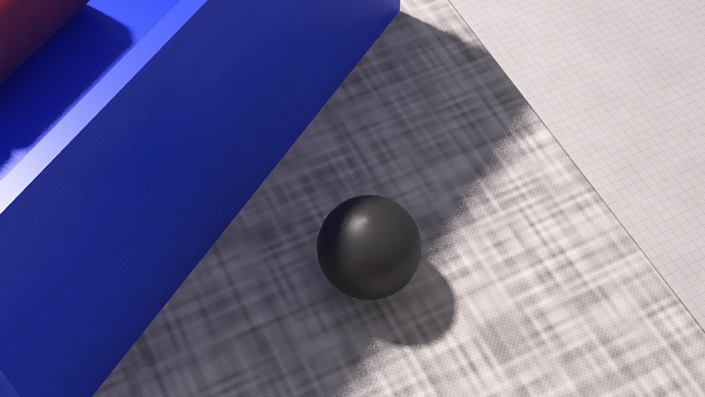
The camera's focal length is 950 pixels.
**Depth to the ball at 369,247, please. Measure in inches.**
13.9 inches.

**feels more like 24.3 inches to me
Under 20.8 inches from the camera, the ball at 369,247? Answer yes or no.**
Yes.

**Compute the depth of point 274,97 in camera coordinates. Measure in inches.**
15.4 inches.

